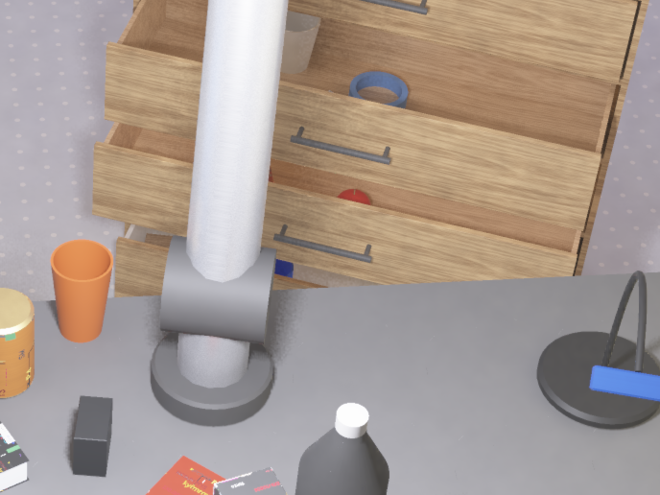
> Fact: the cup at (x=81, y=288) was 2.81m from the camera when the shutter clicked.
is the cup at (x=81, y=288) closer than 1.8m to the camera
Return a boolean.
false
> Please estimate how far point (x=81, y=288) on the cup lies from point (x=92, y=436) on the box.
0.24m
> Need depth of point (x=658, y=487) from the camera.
2.8m
